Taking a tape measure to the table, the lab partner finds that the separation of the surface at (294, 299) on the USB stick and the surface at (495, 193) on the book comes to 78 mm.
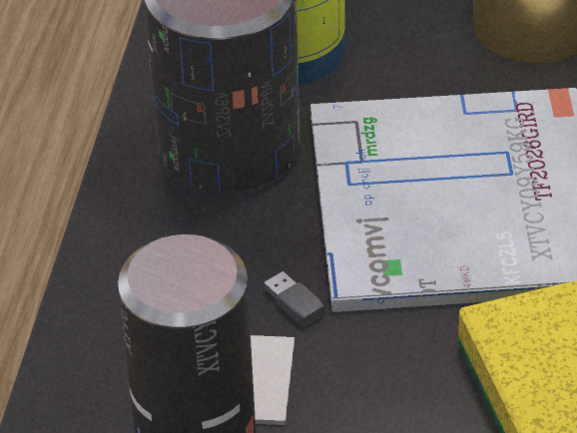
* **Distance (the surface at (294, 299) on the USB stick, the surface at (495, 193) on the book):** 78 mm.
